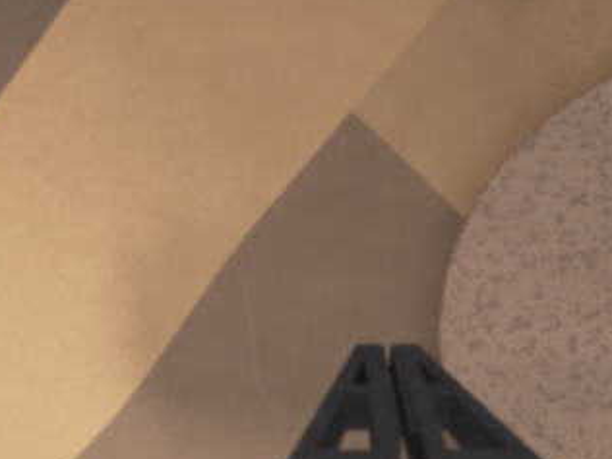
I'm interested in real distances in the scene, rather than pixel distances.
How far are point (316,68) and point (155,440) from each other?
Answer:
3.4 inches.
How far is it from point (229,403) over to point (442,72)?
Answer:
3.1 inches.
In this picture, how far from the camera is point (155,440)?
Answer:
5.7 inches.
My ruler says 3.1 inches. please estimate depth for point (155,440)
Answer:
3.1 inches.
